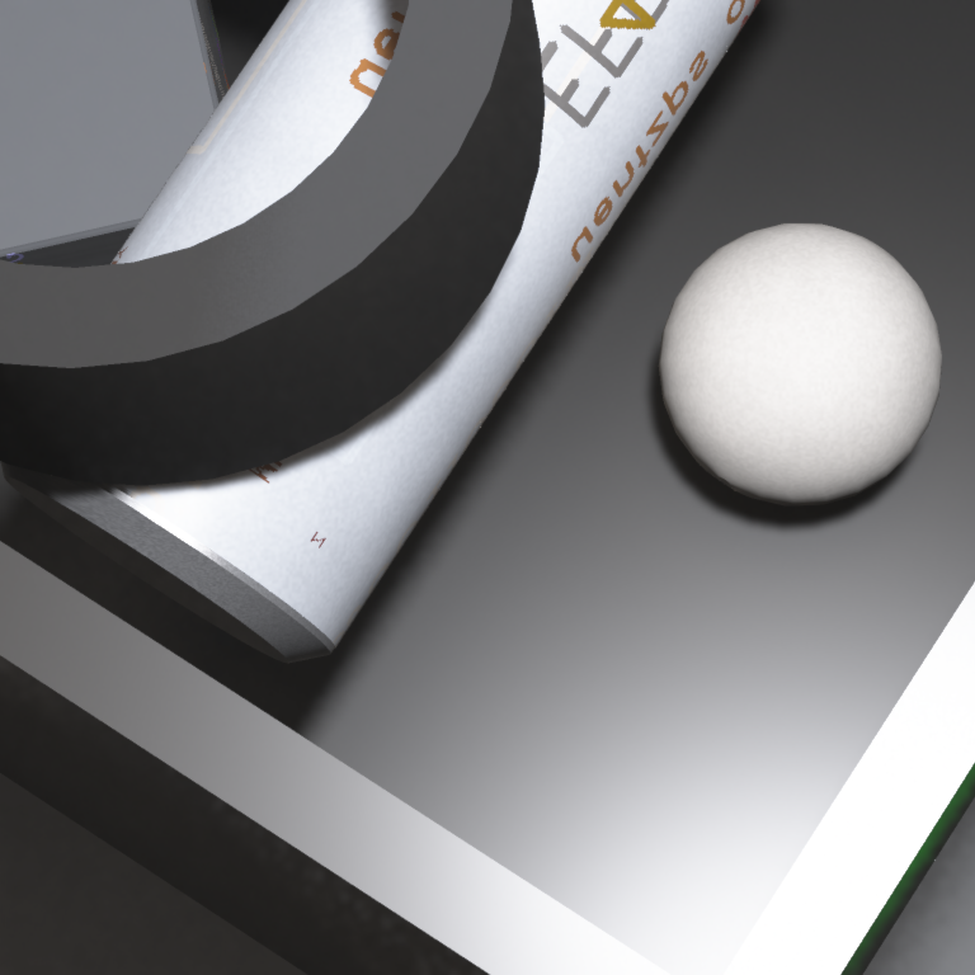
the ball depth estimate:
559 millimetres
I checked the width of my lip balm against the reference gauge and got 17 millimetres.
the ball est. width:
42 millimetres
